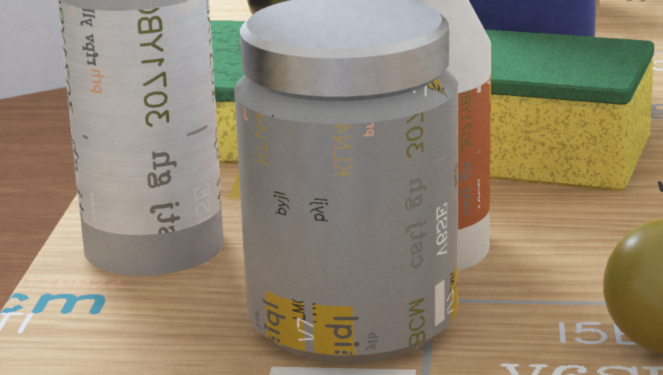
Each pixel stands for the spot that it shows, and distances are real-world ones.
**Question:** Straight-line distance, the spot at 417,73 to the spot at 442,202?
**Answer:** Approx. 4.2 cm.

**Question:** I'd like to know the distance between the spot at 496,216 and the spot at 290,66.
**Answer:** Approx. 15.7 cm.

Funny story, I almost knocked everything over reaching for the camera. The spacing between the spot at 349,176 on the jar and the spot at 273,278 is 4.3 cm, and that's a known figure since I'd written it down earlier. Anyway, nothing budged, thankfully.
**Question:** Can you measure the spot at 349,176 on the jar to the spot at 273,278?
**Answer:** 4.3 cm.

